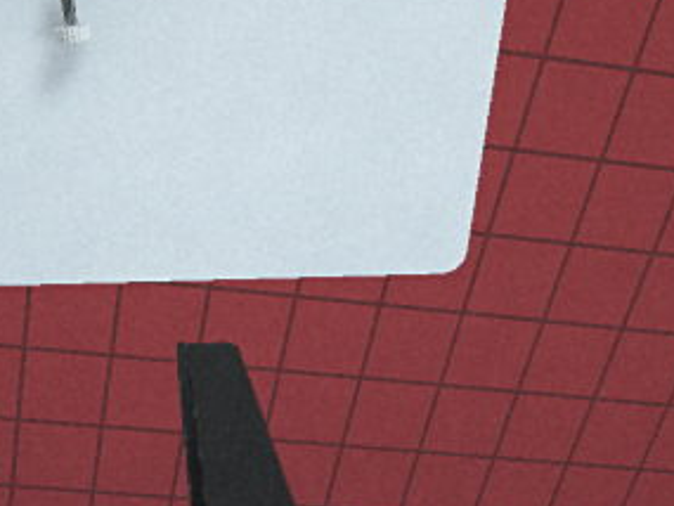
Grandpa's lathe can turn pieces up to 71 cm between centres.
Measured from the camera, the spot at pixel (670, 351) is 51.3 cm away.
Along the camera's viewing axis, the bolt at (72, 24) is 35.3 cm out.
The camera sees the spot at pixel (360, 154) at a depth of 42 cm.
